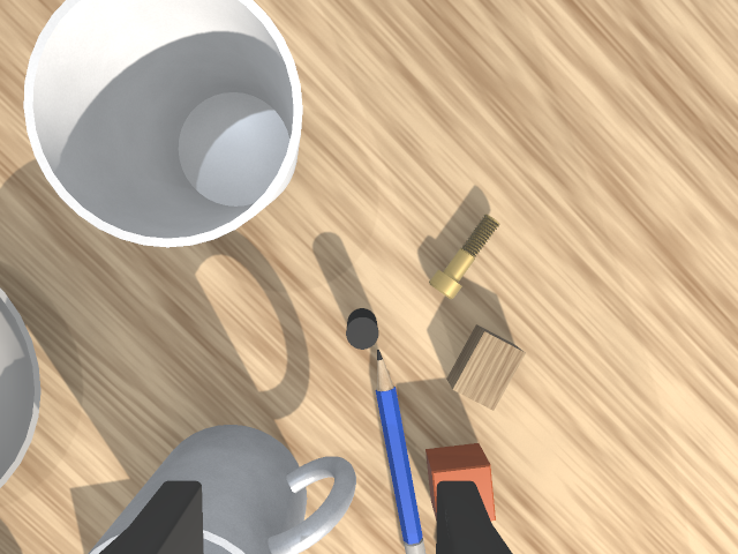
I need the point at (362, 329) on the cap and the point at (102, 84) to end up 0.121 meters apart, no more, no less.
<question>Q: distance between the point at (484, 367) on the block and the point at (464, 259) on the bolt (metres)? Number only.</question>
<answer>0.056</answer>
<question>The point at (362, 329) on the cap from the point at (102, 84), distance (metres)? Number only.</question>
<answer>0.153</answer>
